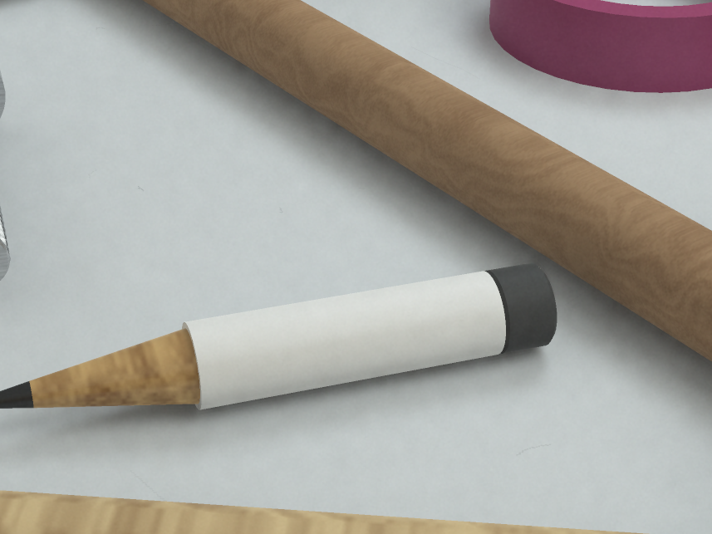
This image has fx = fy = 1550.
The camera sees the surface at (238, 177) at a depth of 416 millimetres.
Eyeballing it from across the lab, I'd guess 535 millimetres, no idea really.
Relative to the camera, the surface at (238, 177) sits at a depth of 416 millimetres.
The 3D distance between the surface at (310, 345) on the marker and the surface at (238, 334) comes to 15 millimetres.
